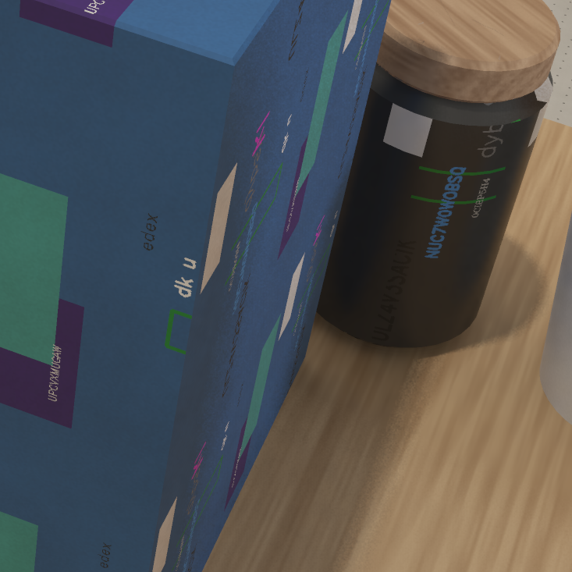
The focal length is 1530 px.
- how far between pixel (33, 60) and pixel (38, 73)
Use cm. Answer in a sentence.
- I get 0.3 centimetres.
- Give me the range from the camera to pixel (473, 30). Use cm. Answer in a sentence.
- It's 46 centimetres away.
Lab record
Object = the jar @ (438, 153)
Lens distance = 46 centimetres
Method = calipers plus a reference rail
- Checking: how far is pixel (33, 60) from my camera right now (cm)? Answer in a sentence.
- That's 27 centimetres.
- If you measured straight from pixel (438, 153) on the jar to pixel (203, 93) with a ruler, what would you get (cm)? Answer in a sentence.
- It comes to 20.7 centimetres.
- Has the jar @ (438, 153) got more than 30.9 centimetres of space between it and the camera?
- yes
